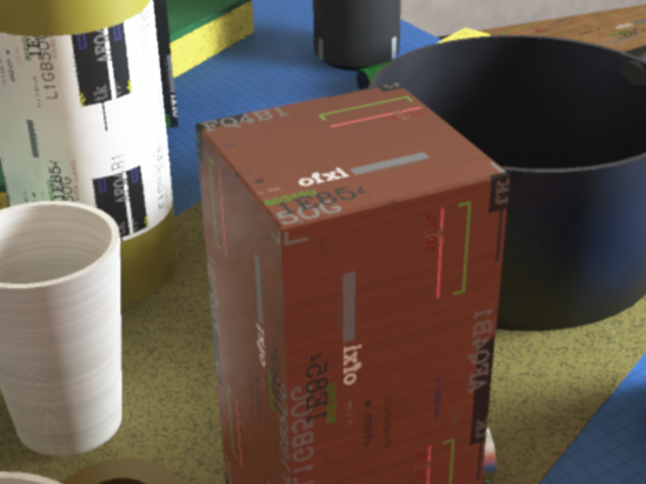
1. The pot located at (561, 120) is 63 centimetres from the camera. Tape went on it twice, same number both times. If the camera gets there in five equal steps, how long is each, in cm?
12.6 centimetres
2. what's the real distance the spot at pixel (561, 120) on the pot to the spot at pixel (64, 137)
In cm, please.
~27.2 centimetres
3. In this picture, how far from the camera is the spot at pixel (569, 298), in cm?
~52.6 centimetres
